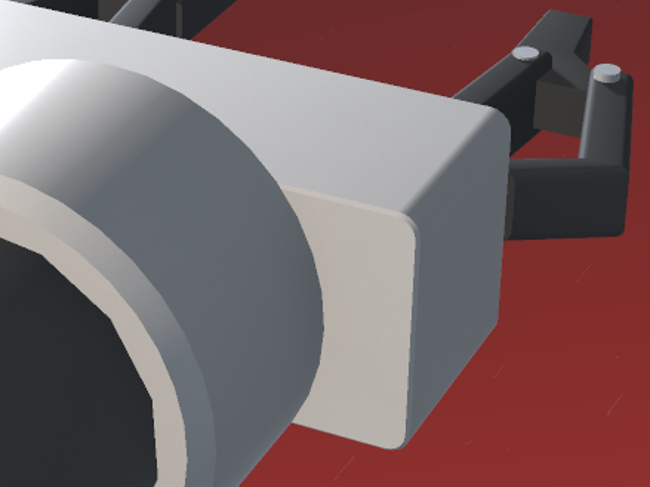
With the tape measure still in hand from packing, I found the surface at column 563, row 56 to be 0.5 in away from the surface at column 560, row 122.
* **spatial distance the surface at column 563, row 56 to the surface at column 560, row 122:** 0.5 in
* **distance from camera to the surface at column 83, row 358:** 12.6 in
